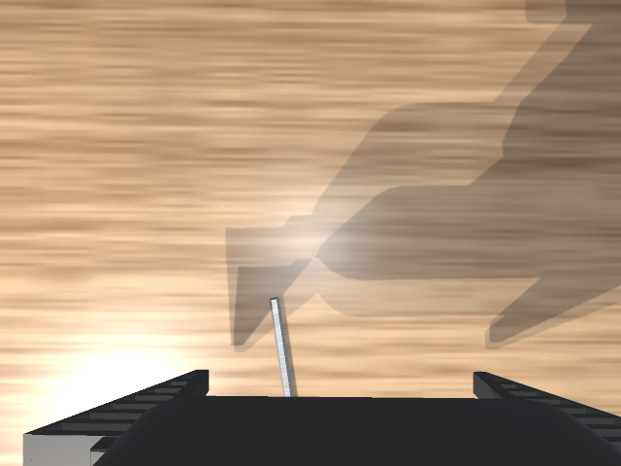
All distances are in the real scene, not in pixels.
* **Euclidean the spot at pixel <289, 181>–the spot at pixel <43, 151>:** 11.2 centimetres
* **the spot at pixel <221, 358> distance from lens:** 16.1 centimetres
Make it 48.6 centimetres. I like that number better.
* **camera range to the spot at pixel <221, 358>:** 16.1 centimetres
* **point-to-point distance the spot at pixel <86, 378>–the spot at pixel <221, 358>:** 6.3 centimetres
